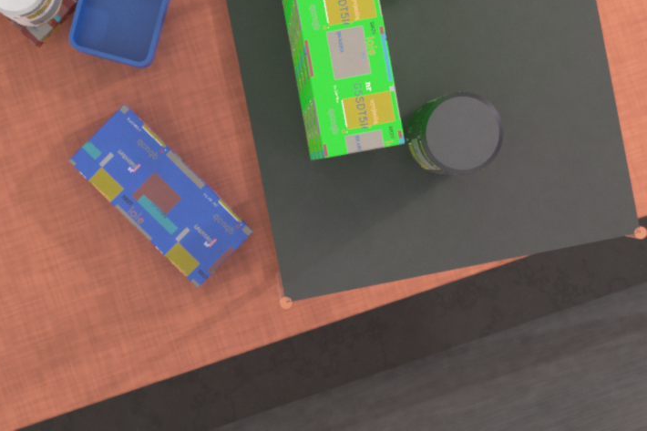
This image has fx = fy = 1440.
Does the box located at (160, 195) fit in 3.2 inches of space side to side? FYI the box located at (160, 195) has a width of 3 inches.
Yes
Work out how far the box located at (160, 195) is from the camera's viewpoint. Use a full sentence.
The camera sees the box located at (160, 195) at a depth of 54.3 inches.
